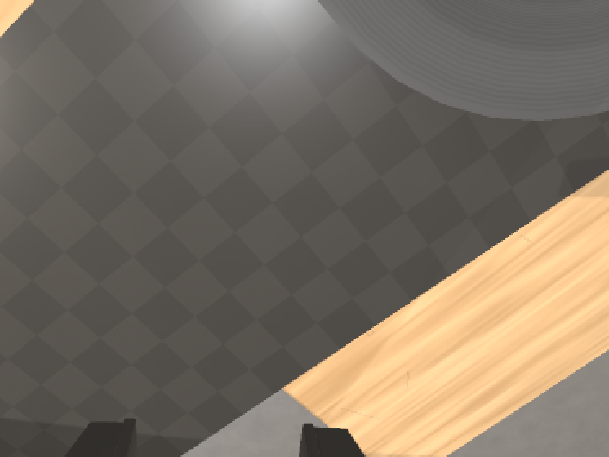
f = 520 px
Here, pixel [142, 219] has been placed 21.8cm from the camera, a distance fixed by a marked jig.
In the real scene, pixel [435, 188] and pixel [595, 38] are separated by 7.6cm, point to point.
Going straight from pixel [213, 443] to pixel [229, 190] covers 127.3cm.
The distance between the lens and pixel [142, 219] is 21.8cm.
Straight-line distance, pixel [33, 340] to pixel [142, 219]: 8.4cm.
